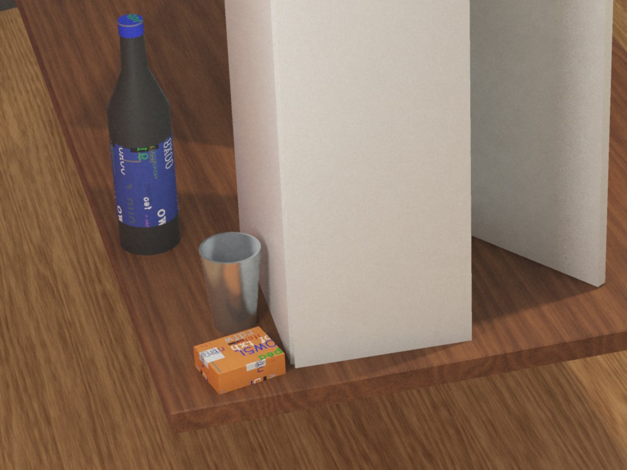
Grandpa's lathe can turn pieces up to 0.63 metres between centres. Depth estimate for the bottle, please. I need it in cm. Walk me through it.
Real size ~ 7.4 cm
Opposite edges: (109, 137), (171, 132)
Size in pixels = sqrt((171 - 109)**2 + (137 - 132)**2) = 62 px
Focal length ~ 2270 px
Depth = focal length * real size / size in pixels = 2270 * 7.4 / 62 = 270.9 cm
